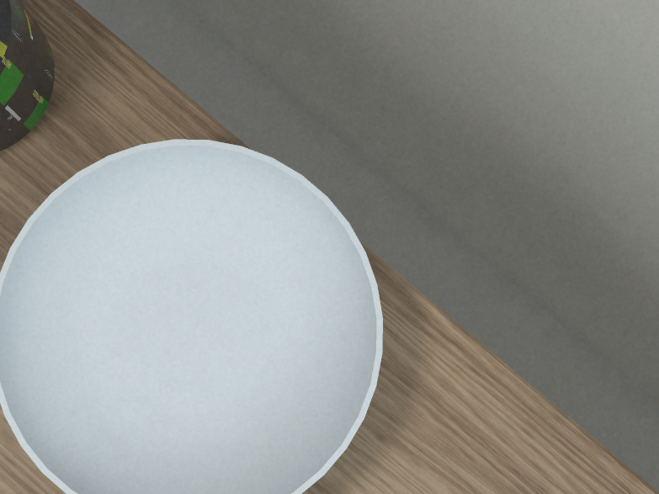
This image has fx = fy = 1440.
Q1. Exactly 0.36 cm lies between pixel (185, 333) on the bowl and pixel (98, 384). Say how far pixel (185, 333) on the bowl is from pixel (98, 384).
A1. It looks closer to 5 cm, so I'd double-check that 0.36 cm.

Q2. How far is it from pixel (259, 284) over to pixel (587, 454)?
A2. Approx. 18.7 cm.

